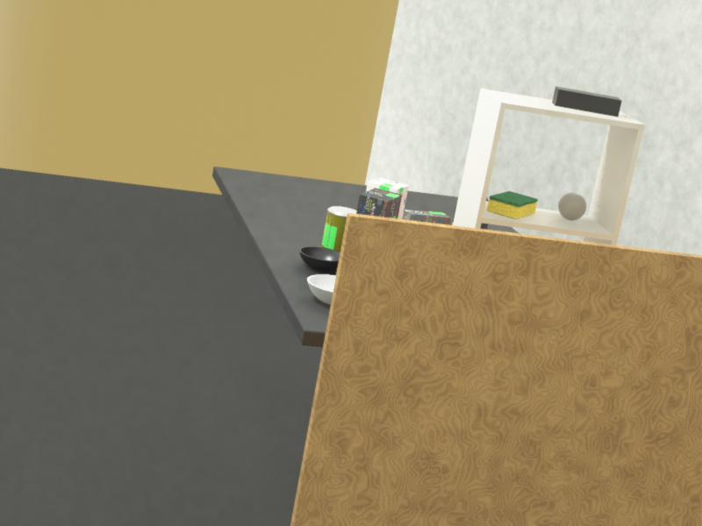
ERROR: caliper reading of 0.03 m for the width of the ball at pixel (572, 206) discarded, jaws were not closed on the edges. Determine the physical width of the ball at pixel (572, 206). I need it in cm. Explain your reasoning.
Depth ≈ 275.1 cm
Edge pixels: (558, 206), (585, 206)
Size in the image = 585 - 558 = 27 px
Focal length ≈ 1380 px
Real size = depth × size in the image / focal length = 275.1 × 27 / 1380 = 5.4 cm
